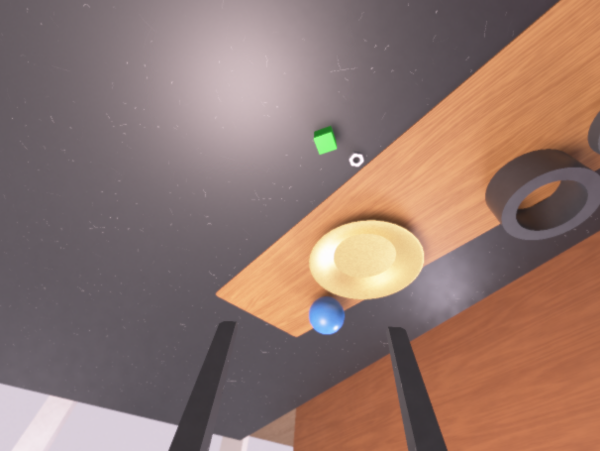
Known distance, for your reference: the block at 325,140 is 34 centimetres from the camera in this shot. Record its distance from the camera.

34 centimetres

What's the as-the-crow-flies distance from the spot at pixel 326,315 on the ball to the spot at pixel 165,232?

around 31 centimetres

